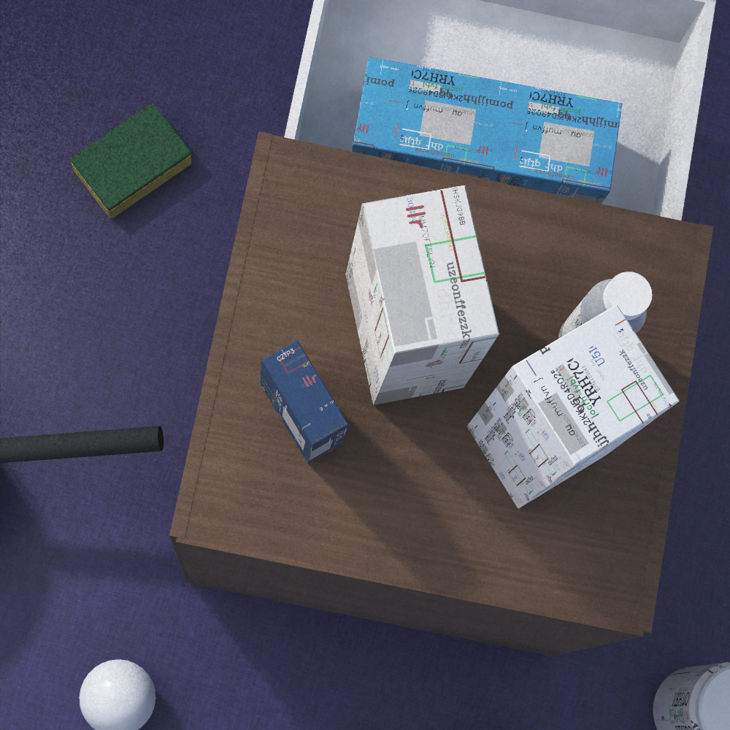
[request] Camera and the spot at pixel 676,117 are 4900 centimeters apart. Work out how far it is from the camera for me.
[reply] That 4900 centimeters doesn't fit this picture. I'd estimate 135.1 centimeters.
